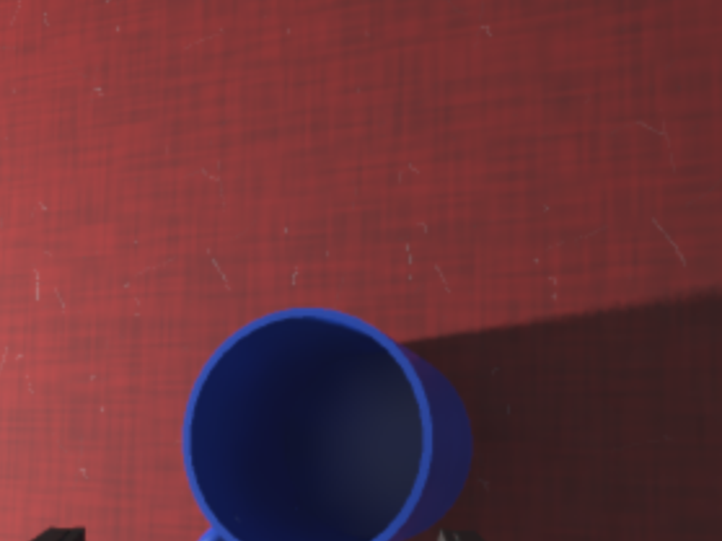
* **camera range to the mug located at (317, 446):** 36.1 cm
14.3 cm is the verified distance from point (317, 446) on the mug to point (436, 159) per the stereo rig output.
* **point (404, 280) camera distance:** 37.2 cm
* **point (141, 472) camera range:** 38.5 cm
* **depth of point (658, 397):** 33.2 cm
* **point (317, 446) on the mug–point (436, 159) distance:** 14.3 cm
